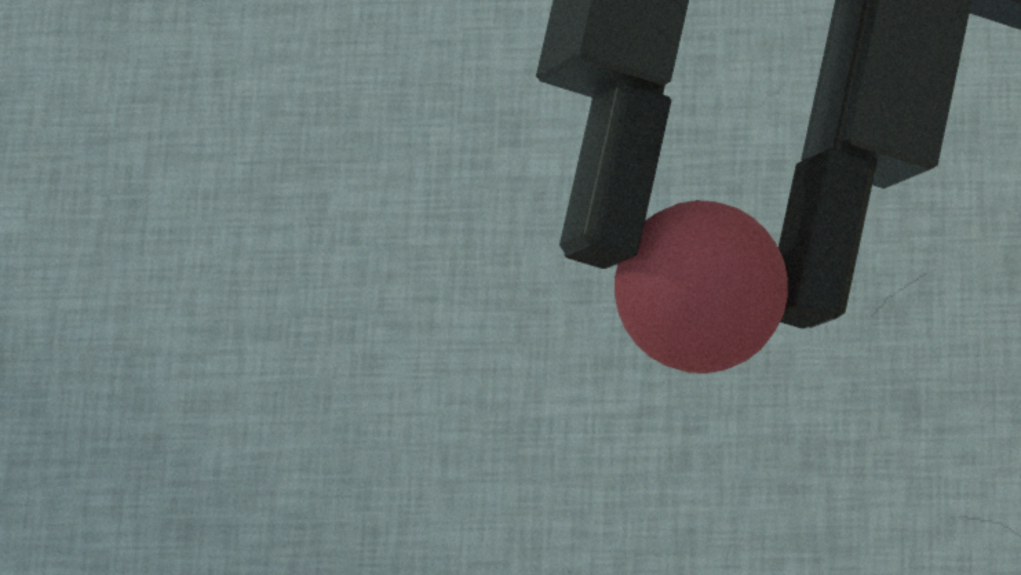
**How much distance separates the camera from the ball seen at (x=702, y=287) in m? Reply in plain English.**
1.095 metres from the camera.

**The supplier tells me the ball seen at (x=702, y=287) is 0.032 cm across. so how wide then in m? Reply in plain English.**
I think there's been a mix-up: it looks like 0.032 metres, not 0.032 cm.

